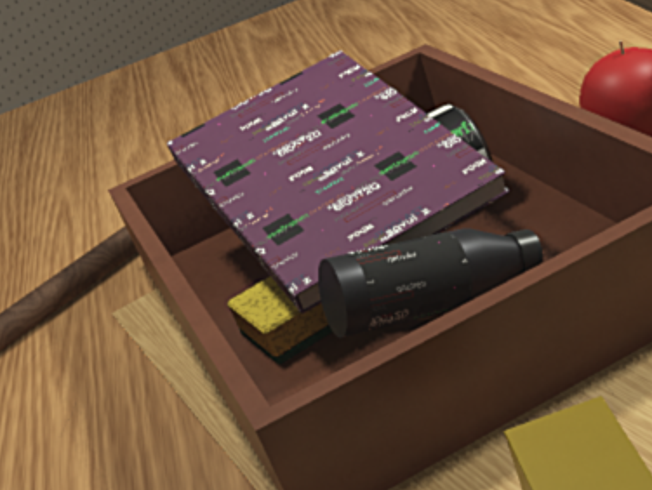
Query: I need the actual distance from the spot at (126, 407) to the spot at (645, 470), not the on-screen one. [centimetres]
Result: 39.4 centimetres
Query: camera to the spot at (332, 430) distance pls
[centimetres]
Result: 53.6 centimetres
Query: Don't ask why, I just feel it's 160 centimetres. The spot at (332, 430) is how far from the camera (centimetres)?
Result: 53.6 centimetres
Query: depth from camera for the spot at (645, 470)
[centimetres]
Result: 43.9 centimetres
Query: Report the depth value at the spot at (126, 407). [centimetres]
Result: 72.4 centimetres
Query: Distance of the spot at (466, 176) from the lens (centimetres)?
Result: 67.8 centimetres
